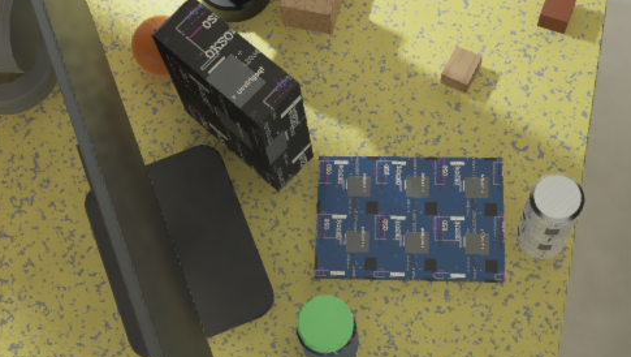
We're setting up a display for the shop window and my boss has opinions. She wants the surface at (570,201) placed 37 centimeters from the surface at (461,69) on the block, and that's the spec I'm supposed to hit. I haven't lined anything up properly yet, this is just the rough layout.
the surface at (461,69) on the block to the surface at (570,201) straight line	25 centimeters
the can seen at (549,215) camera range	103 centimeters
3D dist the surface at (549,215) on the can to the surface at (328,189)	27 centimeters
